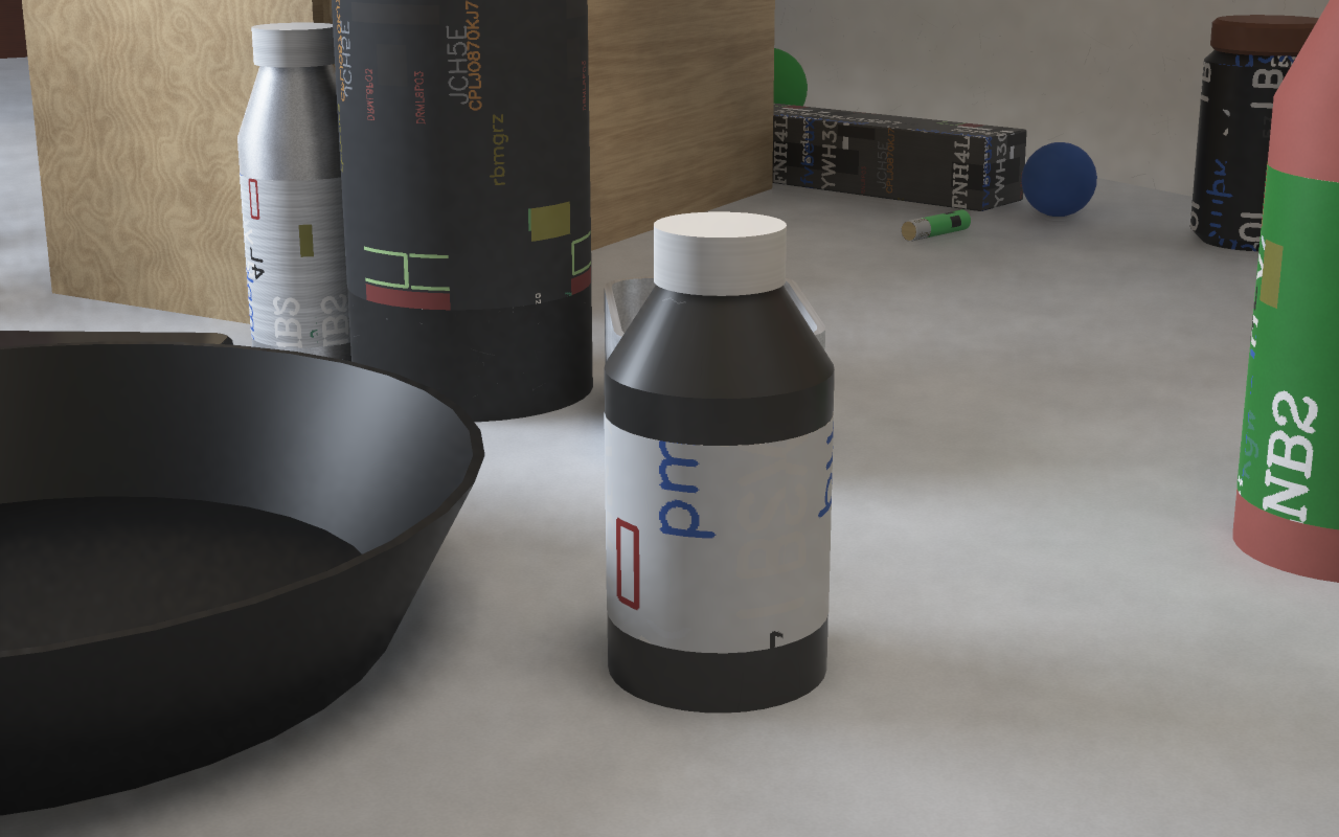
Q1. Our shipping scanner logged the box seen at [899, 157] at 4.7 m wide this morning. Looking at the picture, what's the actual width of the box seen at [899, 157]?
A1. About 4.7 centimetres, going by the photo. Is 4.7 m a typo?

